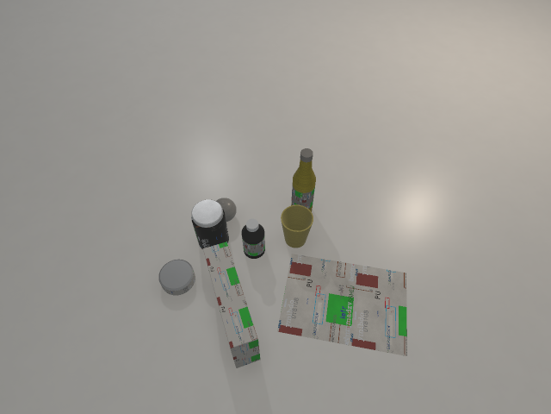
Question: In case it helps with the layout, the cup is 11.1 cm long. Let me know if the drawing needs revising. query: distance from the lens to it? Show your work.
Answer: Real span: about 11.1 cm (as stated)
Edge pixels: (297, 205), (297, 247)
Apparent span = 247 - 205 = 42 px
Focal length: about 390 px
Distance = focal length * real span / apparent span = 390 * 11.1 / 42 = 103.1 cm
